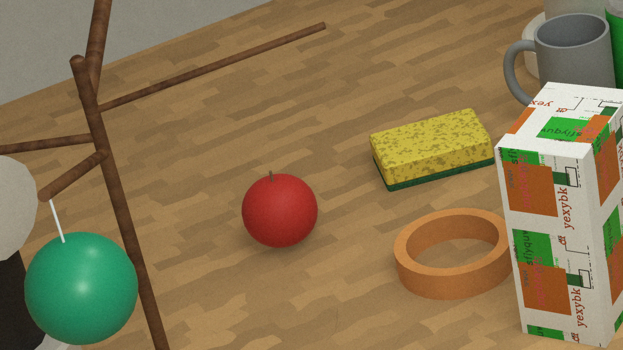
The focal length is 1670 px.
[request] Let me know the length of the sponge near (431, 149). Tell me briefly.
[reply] About 103 mm.
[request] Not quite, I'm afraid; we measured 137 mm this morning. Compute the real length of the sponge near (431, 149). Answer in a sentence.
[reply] The stated value is 137 mm.
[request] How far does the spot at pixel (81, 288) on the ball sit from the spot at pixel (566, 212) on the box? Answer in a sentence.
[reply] I get 518 mm.
